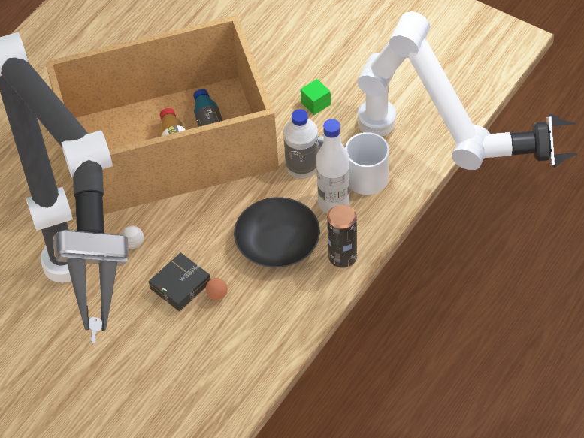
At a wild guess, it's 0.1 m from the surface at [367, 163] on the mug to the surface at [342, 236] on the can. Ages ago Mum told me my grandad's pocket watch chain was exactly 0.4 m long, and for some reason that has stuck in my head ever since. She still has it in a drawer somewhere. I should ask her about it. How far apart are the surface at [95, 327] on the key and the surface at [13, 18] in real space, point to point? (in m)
approx. 2.2 m
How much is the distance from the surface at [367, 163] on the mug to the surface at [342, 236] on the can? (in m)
approx. 0.3 m
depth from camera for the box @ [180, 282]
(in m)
approx. 2.9 m
